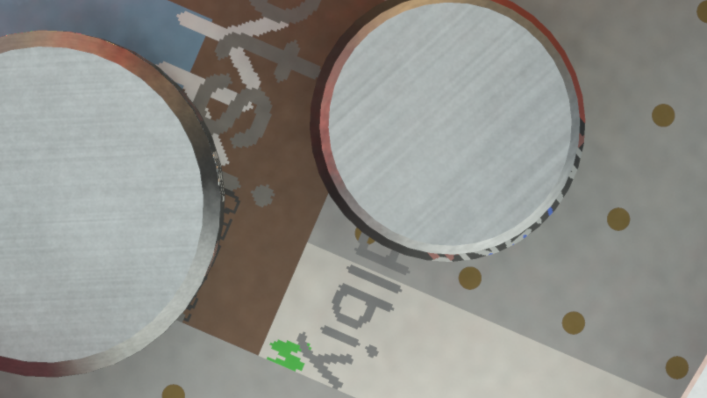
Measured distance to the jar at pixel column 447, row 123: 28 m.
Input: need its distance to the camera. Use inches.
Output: Roughly 28.4 inches. The 28 m figure must have the wrong number or unit.
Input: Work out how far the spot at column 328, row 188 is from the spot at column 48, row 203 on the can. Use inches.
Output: approximately 3.3 inches
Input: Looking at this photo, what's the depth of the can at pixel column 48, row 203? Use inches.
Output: approximately 31.1 inches
